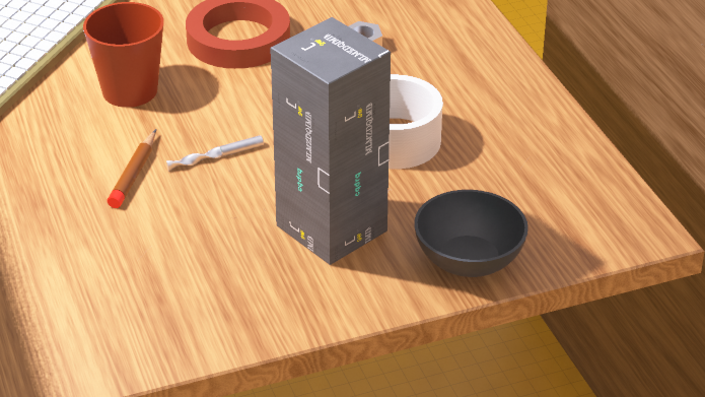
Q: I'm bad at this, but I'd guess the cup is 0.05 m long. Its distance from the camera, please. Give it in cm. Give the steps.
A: True span ≈ 11.0 cm
Edges: (123, 2), (123, 107)
Span in pixels = 107 - 2 = 105 px
Focal length ≈ 1660 px
Depth = focal length * true span / span in pixels = 1660 * 11.0 / 105 = 173.9 cm
